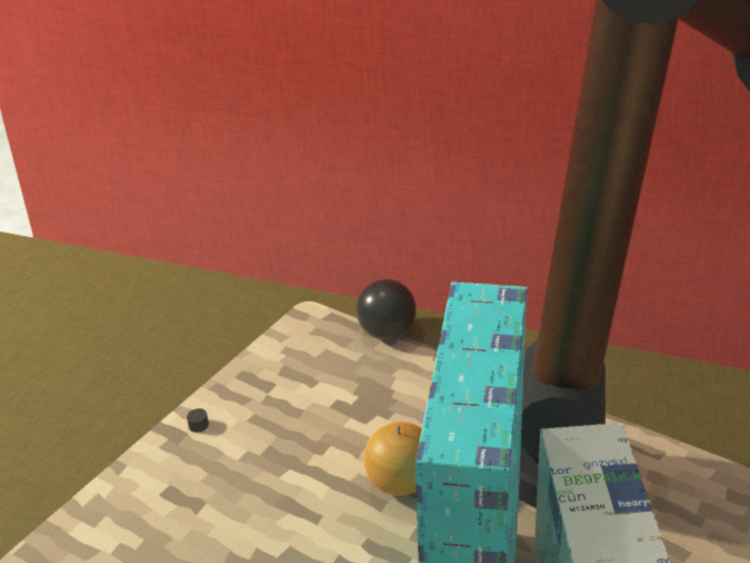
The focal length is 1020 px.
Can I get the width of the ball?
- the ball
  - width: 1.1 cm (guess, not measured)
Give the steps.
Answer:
Depth ≈ 111.4 cm
Edges: (356, 309), (416, 309)
Size in the image = 416 − 356 = 60 px
Real size = depth × size in the image ÷ focal length = 111.4 × 60 ÷ 1020 = 6.6 cm
